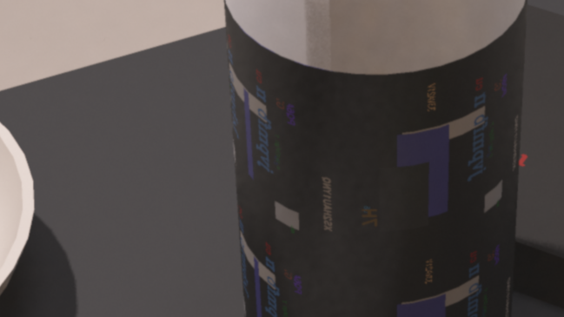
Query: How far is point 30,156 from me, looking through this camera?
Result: roughly 24.6 inches
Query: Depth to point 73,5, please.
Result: roughly 71.5 inches
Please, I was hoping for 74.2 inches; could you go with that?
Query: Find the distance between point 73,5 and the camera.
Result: roughly 71.5 inches
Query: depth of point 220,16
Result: roughly 70.7 inches
